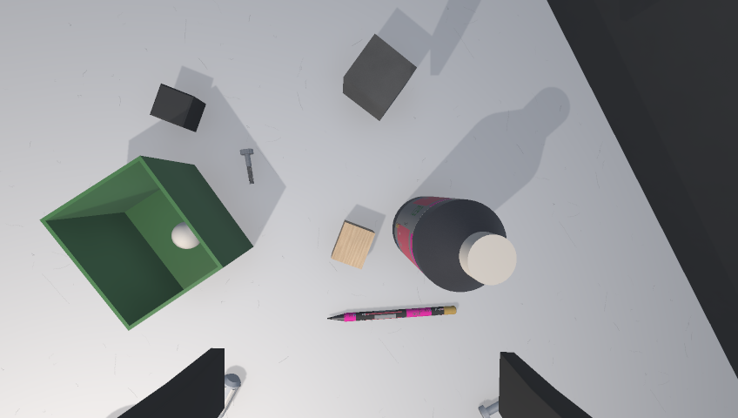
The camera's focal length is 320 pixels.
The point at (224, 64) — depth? 0.303 metres.
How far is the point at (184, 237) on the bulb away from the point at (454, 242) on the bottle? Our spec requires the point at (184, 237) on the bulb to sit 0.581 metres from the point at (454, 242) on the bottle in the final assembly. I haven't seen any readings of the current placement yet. 0.233 metres.
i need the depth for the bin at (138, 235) 0.298 metres.
